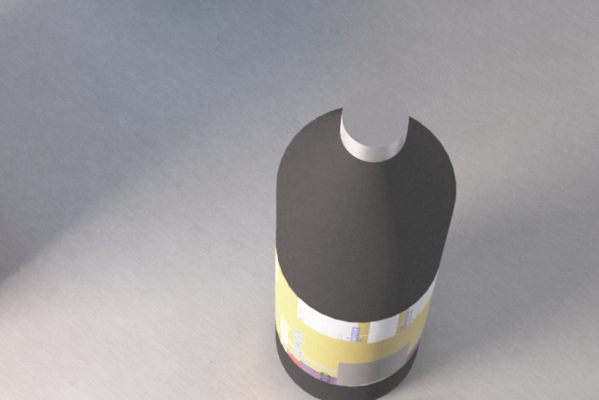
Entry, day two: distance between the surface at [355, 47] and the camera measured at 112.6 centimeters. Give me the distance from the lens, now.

112.6 centimeters

